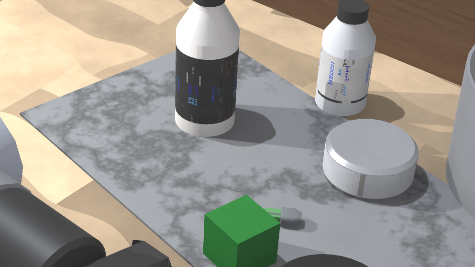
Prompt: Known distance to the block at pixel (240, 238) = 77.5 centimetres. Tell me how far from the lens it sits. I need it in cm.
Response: 77.5 centimetres.

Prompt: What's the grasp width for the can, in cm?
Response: About 8.2 centimetres.

